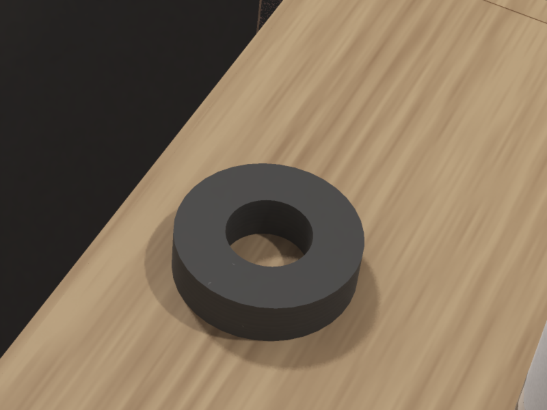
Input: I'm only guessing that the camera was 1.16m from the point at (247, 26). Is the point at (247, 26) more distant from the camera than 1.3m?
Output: Yes.
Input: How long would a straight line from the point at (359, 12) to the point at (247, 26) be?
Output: 1m.
